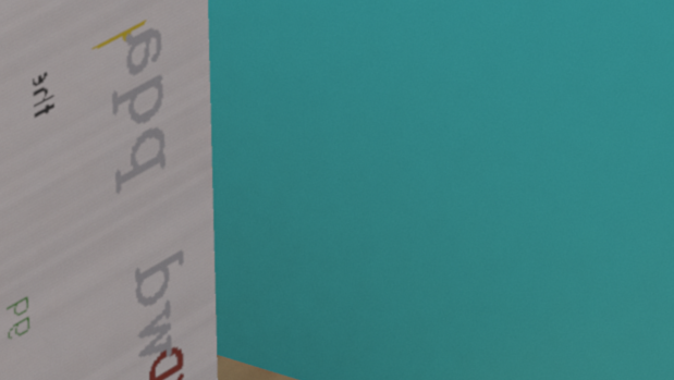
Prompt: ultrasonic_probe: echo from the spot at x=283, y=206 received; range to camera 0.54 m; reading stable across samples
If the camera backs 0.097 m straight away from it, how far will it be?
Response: Going by the figure you gave, it's 0.637 m.

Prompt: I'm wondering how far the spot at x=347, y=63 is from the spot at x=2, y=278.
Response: 0.215 m

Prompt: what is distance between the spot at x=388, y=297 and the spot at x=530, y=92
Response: 0.046 m

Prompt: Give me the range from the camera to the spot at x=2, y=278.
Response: 0.31 m.

